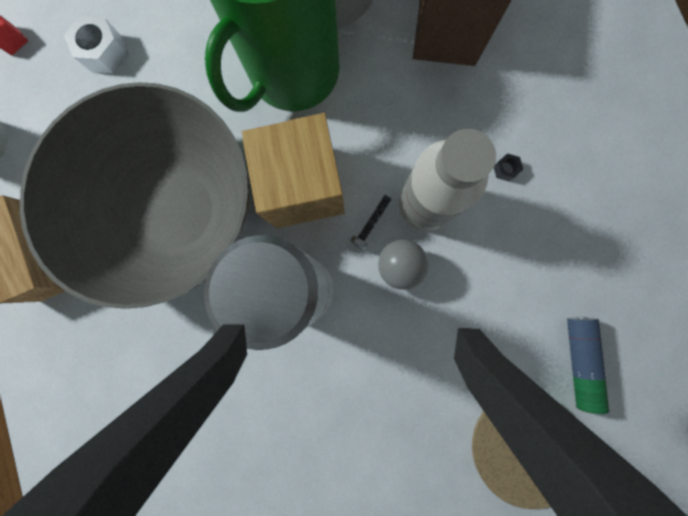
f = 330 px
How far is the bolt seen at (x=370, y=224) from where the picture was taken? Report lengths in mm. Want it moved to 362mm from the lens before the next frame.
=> 275mm
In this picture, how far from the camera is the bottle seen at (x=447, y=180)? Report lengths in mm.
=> 187mm
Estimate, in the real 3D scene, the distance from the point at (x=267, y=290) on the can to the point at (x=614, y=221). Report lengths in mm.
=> 298mm
